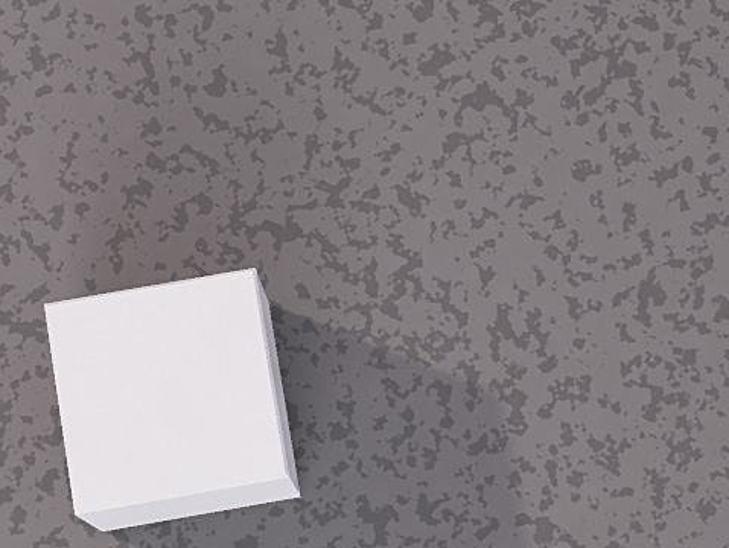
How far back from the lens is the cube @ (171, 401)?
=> The cube @ (171, 401) sits about 31.6 cm away.
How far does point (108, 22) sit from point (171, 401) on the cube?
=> roughly 6.5 cm
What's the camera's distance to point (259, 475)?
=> Approximately 31.4 cm.
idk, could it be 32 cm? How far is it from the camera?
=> Maybe 31.4 cm.
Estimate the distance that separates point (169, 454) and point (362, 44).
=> approx 7.1 cm
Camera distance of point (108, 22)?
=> Maybe 35.3 cm.
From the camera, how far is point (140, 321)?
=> Close to 31.8 cm.
